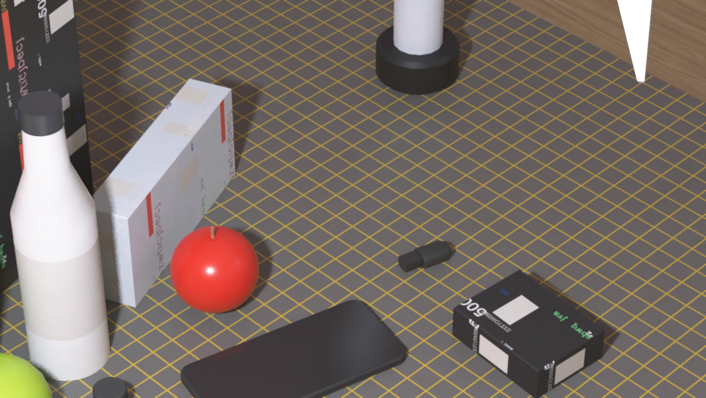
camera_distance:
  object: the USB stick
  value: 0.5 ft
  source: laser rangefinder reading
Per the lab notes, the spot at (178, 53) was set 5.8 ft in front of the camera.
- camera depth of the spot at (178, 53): 5.8 ft
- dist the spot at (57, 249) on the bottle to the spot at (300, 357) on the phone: 0.7 ft
